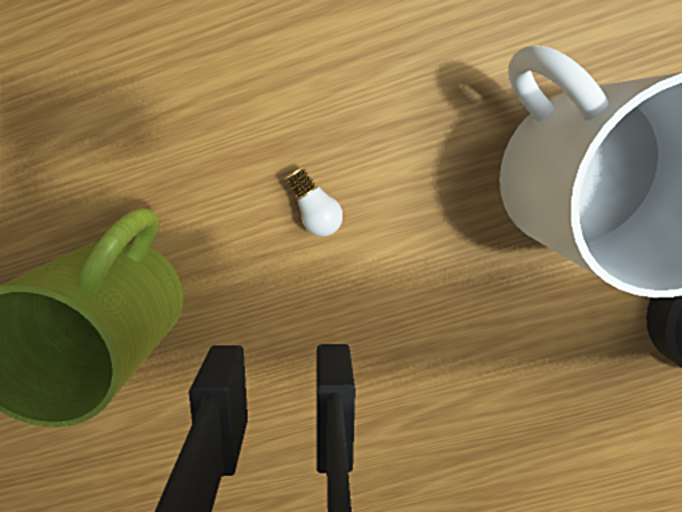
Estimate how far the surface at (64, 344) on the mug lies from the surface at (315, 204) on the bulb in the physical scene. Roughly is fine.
17 cm.
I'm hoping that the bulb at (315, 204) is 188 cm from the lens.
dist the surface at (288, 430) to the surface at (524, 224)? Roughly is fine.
21 cm.
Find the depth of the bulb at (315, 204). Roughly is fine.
22 cm.
